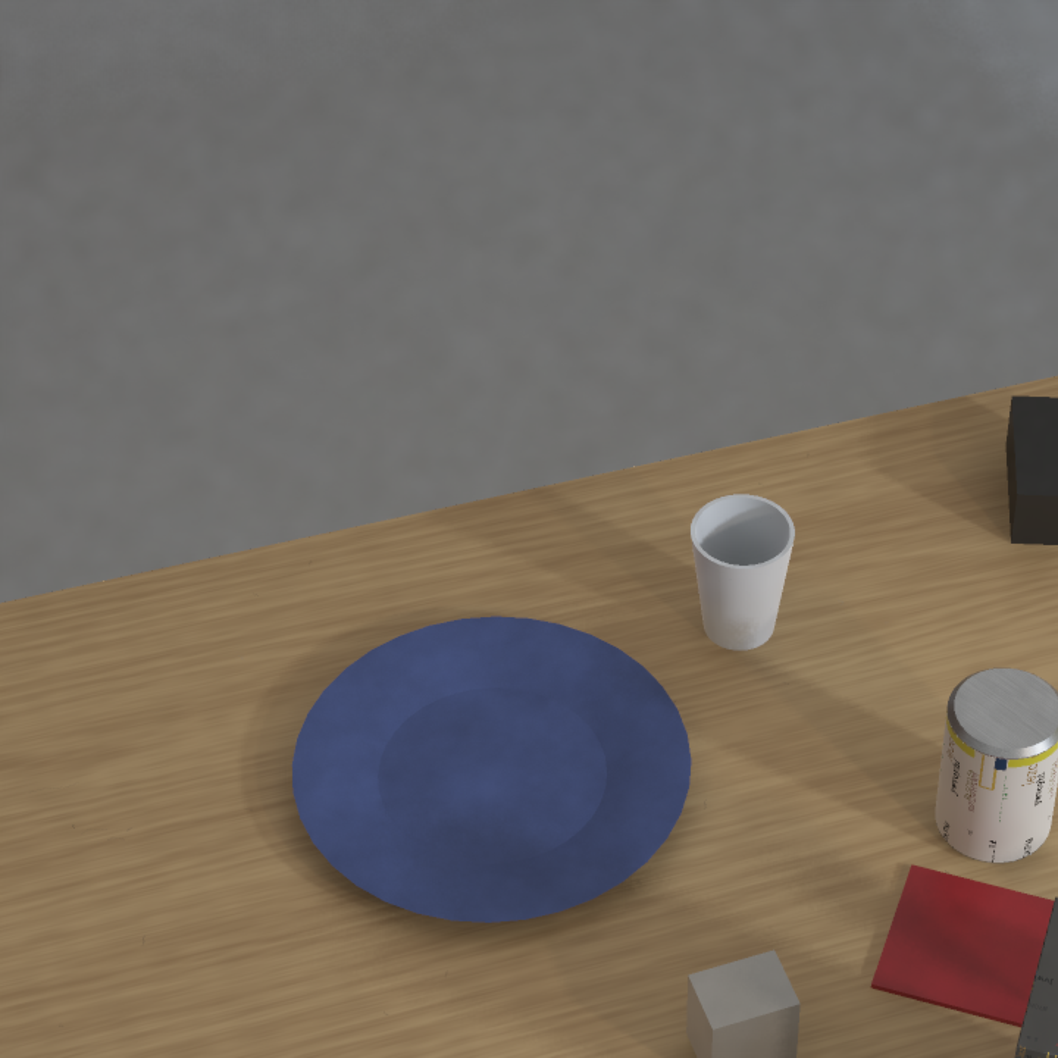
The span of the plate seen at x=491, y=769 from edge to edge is 0.8ft.
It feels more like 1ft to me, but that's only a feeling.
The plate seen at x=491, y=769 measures 0.8ft across.
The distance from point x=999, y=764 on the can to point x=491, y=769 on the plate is 1.1ft.
